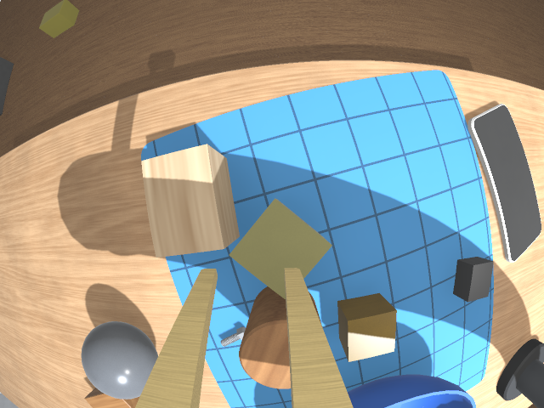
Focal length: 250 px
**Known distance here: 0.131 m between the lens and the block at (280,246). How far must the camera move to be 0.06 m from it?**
0.071 m

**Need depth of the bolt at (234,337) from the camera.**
0.167 m

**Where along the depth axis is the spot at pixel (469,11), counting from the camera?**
0.977 m

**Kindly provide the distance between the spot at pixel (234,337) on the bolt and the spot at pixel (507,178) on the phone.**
0.272 m

